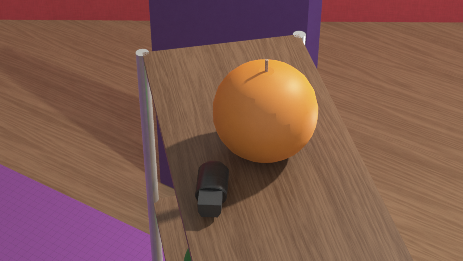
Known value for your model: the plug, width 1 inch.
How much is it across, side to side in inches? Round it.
1 inch
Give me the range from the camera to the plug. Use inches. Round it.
Around 28 inches
